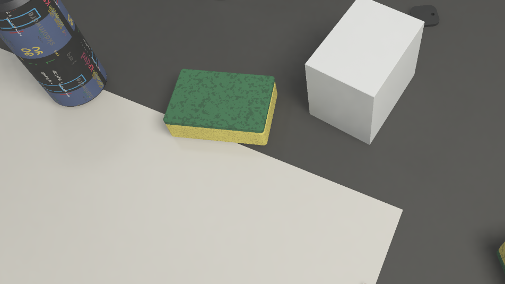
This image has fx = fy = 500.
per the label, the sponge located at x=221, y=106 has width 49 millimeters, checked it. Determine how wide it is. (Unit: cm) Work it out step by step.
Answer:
Real size = 4.9 cm (given)
No estimate is needed, so the answer is 4.9 cm.
